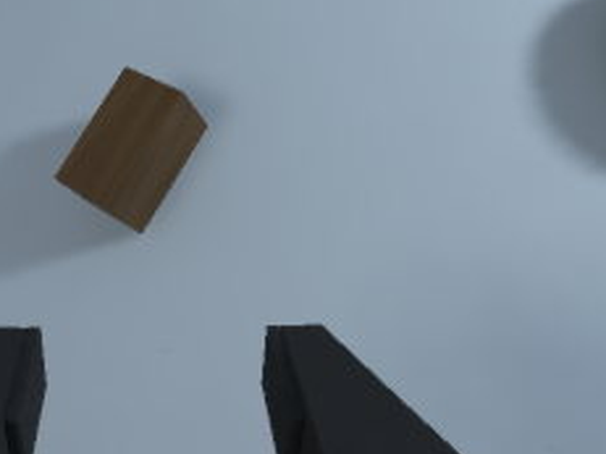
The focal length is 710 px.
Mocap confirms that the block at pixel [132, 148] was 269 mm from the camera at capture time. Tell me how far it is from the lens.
269 mm

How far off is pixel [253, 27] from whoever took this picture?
~314 mm

